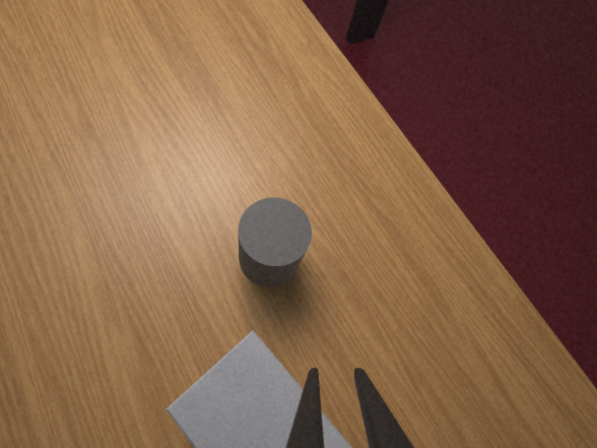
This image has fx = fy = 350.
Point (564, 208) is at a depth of 151.3 centimeters.
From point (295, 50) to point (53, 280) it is 27.9 centimeters.
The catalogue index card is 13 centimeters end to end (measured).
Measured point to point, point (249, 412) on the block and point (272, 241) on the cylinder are 8.8 centimeters apart.
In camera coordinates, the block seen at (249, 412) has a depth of 15.9 centimeters.
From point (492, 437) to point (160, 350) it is 22.4 centimeters.
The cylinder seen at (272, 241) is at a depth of 20.3 centimeters.
